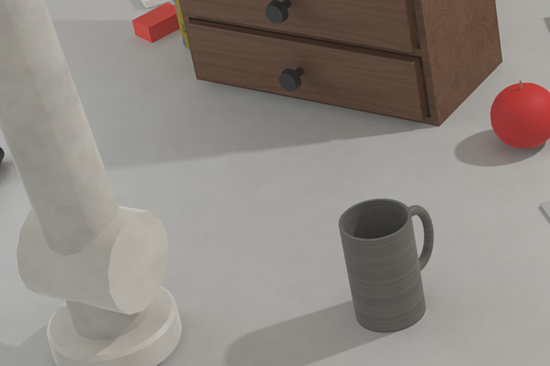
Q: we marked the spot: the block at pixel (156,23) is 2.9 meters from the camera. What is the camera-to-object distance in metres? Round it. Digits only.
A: 2.9
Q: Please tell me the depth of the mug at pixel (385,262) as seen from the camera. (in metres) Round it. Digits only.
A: 2.1
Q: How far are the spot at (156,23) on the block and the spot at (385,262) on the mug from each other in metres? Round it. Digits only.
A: 0.9
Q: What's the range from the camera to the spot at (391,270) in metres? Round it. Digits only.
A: 2.1
